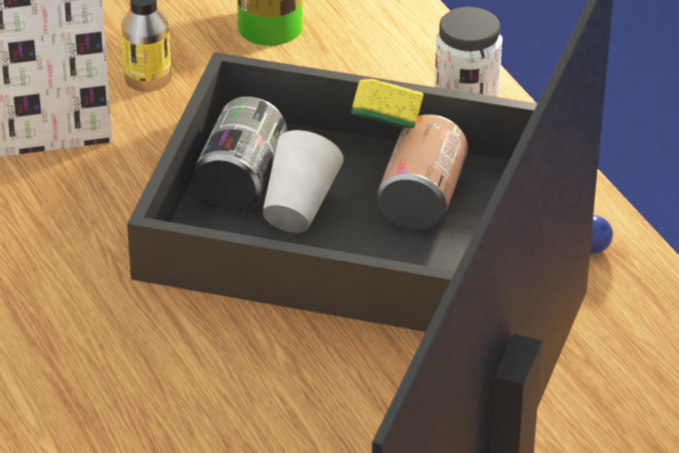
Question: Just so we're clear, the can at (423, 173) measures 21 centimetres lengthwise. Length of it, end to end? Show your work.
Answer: Real size = 21.0 cm (as stated)
So the length is 21.0 cm.
